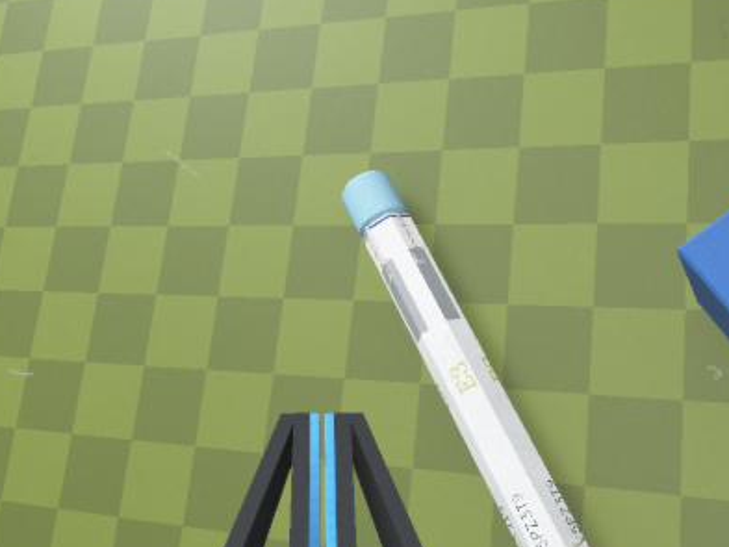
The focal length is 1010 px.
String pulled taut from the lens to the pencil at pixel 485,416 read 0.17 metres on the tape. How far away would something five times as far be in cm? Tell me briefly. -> It works out to 85 centimetres.
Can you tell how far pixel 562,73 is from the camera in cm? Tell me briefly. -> Along the camera's viewing axis, pixel 562,73 is 19 centimetres out.
